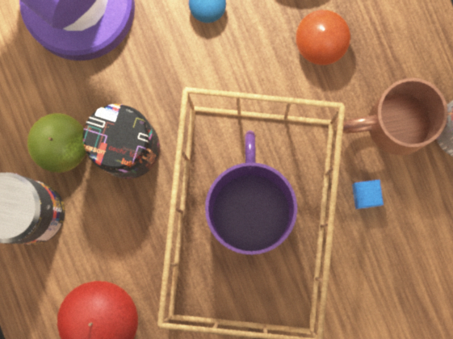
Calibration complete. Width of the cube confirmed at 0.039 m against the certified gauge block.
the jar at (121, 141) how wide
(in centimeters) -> 8.9 cm
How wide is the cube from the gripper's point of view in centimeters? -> You said it's 3.9 cm.
